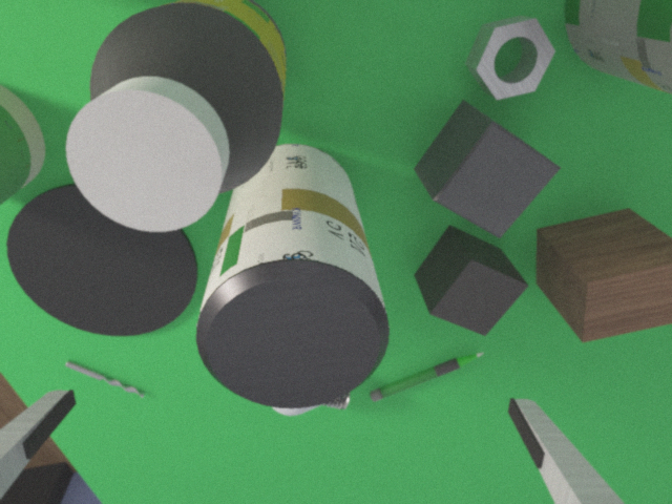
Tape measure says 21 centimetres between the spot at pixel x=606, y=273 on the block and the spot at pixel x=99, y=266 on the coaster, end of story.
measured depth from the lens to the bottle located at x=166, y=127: 7 centimetres
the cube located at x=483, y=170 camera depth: 16 centimetres
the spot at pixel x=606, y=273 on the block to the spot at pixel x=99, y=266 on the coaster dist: 21 centimetres
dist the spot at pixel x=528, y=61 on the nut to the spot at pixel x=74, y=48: 16 centimetres
